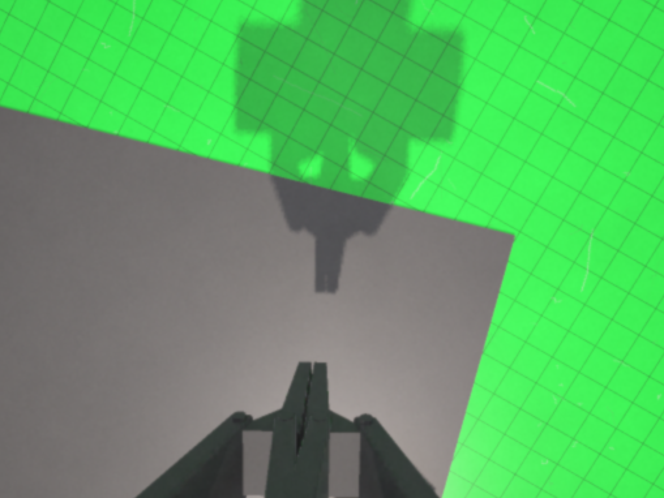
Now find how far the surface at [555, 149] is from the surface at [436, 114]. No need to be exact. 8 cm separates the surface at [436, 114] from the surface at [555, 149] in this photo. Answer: 8 cm
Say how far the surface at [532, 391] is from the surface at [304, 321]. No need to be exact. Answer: roughly 16 cm
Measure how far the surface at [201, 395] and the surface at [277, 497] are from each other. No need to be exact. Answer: roughly 18 cm
